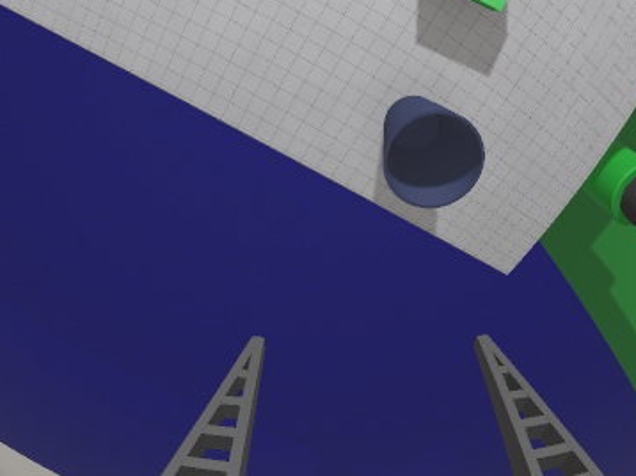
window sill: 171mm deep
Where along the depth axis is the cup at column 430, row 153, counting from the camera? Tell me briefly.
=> Roughly 414mm.
